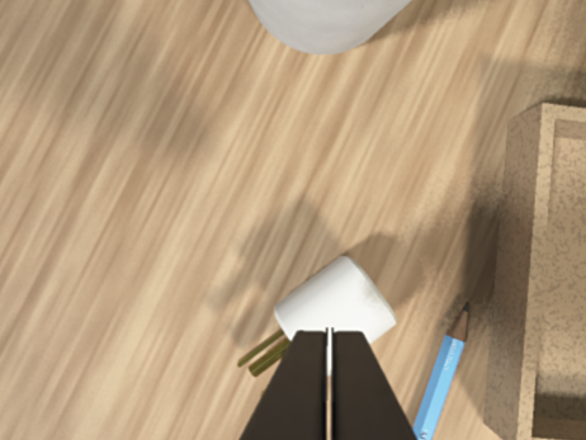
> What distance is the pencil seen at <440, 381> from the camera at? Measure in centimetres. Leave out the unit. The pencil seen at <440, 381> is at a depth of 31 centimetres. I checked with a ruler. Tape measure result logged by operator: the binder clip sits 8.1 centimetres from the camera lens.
31
